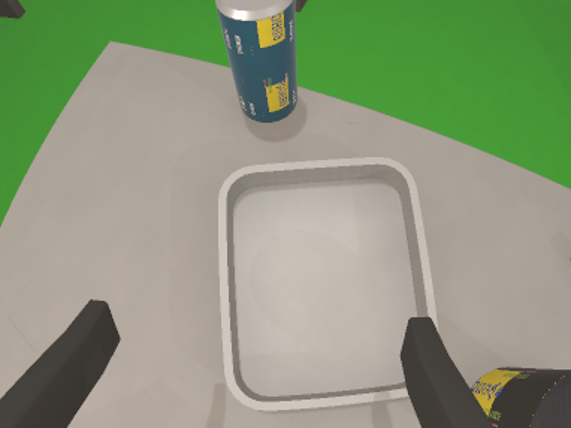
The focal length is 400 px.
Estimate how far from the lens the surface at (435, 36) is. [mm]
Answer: Roughly 1500 millimeters from the viewpoint.
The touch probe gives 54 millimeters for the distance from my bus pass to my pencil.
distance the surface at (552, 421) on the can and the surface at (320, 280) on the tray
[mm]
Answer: Estimated: 193 millimeters.
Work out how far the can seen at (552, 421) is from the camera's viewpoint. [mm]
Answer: It's 161 millimeters away.
